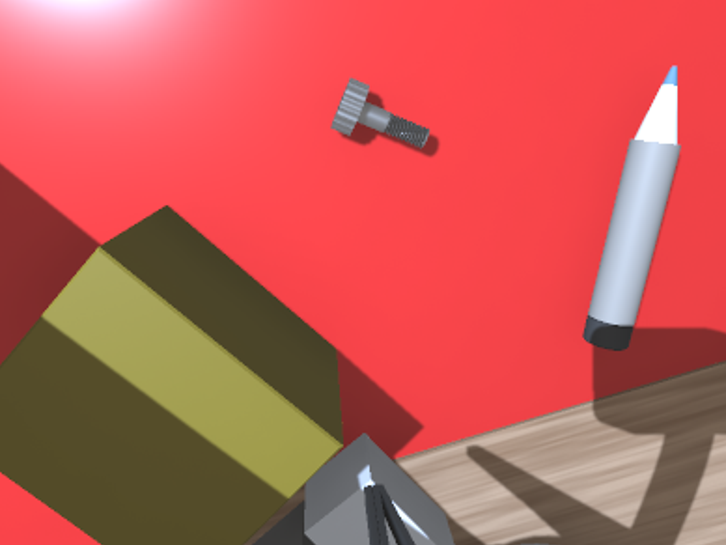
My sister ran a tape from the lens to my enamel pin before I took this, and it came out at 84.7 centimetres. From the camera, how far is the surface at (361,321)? It's about 25.9 centimetres away.
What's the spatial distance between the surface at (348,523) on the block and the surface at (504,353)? They're about 9.4 centimetres apart.
